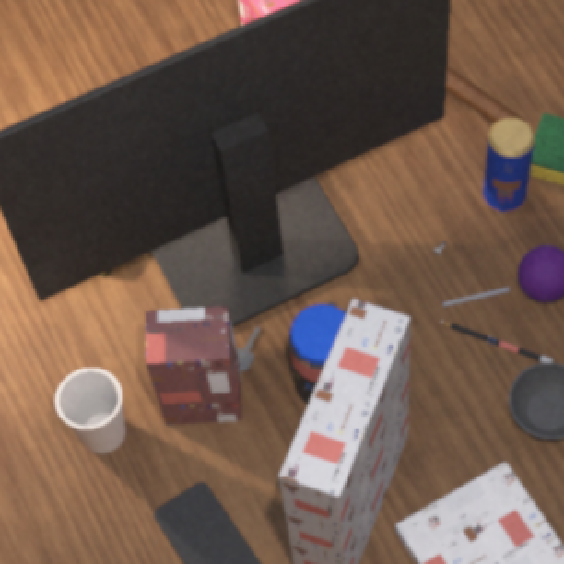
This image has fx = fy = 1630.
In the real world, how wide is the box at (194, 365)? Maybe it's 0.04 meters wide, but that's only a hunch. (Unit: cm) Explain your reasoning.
Depth ≈ 172.4 cm
Edge pixels: (148, 368), (238, 362)
Apparent size = √((238 - 148)² + (368 - 362)²) = 90 px
Actual size = depth · apparent size / focal length = 172.4 · 90 / 1630 = 9.5 cm
